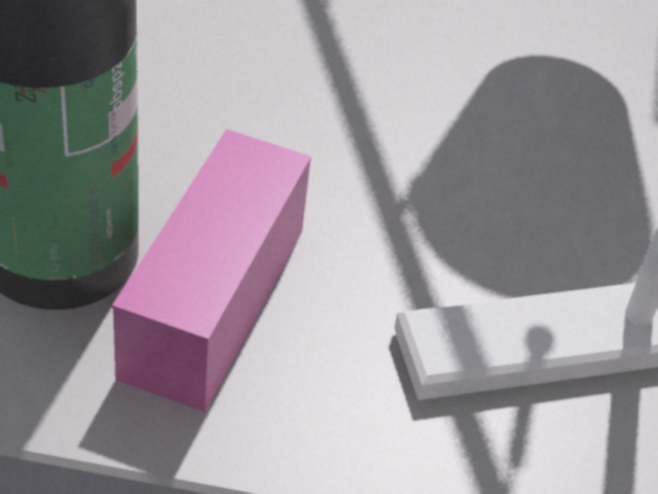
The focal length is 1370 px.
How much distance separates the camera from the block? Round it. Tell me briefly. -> It's about 42 cm away.
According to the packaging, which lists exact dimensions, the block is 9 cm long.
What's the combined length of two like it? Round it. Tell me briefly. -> That comes to 18 cm.
